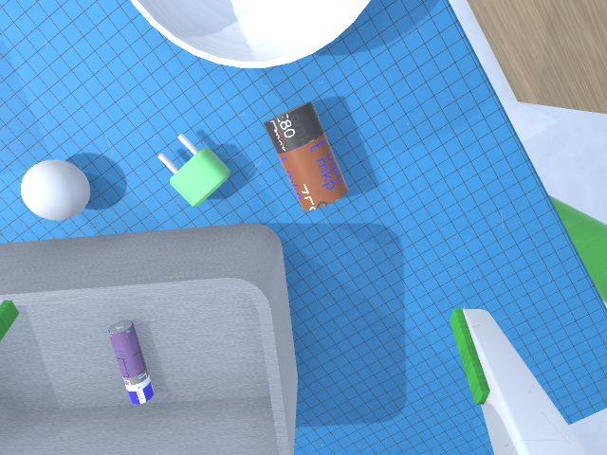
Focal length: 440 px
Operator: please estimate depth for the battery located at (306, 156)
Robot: 0.265 m
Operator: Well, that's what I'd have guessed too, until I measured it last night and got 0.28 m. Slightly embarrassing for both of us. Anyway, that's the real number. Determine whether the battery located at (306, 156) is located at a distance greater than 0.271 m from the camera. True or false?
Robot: true
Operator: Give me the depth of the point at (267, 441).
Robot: 0.334 m
